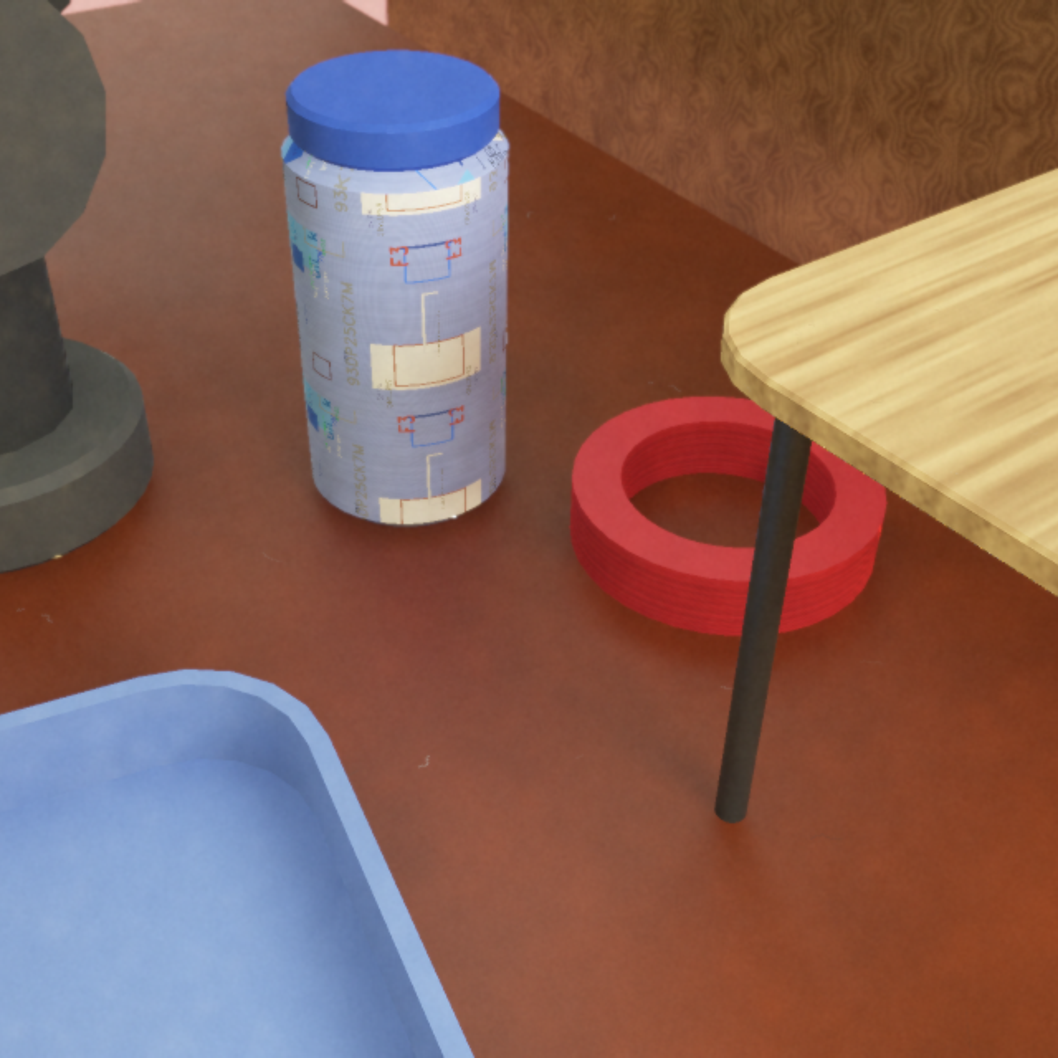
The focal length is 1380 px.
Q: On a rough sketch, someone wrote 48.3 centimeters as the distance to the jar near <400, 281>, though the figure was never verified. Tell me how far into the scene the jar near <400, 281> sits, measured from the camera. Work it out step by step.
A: Real size ~ 16.1 cm
Endpoints: (394, 52), (394, 524)
Size in pixels = 524 - 52 = 472 px
Depth = focal length * real size / size in pixels = 1380 * 16.1 / 472 = 47.1 cm
